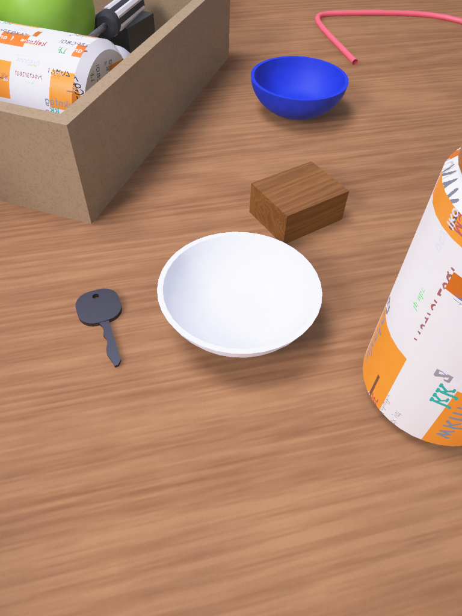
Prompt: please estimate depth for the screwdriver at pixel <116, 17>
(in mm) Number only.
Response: 432

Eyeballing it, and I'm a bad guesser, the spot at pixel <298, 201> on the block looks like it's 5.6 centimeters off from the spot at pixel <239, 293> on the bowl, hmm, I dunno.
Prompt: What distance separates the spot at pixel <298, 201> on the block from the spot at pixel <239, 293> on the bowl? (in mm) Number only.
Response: 79

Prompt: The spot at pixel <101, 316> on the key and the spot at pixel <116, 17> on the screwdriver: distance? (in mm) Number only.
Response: 306

